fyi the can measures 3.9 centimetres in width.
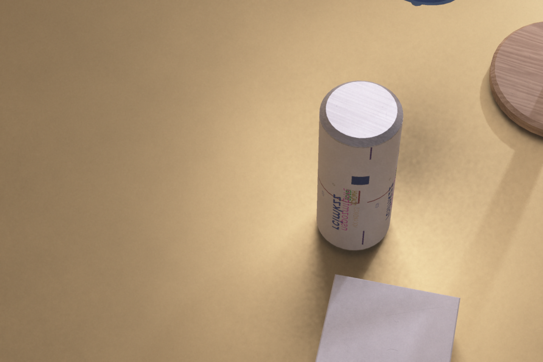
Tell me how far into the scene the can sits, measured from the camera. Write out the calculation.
Actual span: about 3.9 cm (given)
Endpoints: (318, 164), (396, 166)
Apparent span = sqrt((396 - 318)^2 + (166 - 164)^2) = 78 px
Focal length: about 1150 px
Distance = focal length * actual span / apparent span = 1150 * 3.9 / 78 = 57.5 cm
